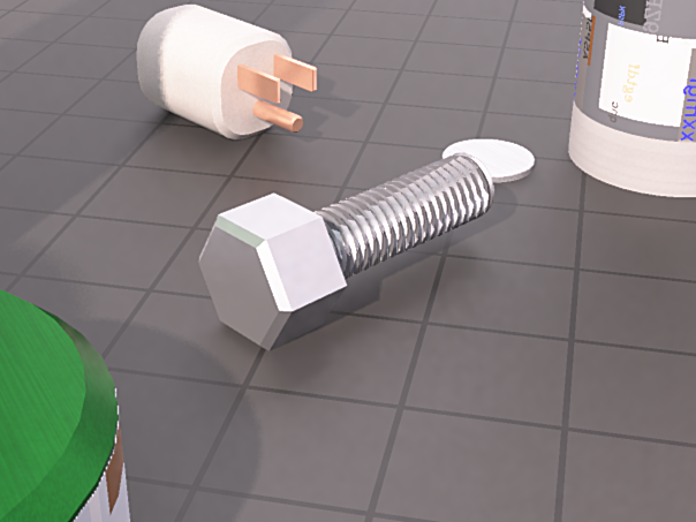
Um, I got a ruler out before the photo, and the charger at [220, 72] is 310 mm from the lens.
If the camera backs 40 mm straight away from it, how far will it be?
350 mm
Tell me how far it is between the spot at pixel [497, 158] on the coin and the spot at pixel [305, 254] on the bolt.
101 mm
